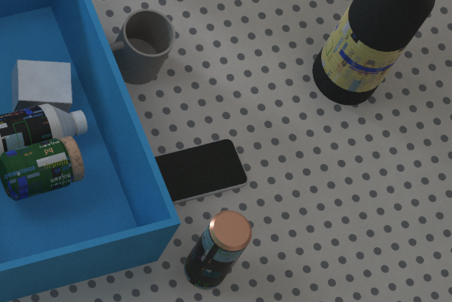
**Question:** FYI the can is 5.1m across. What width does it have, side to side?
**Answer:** 5.1m can't be right. It looks like about 0.05m.

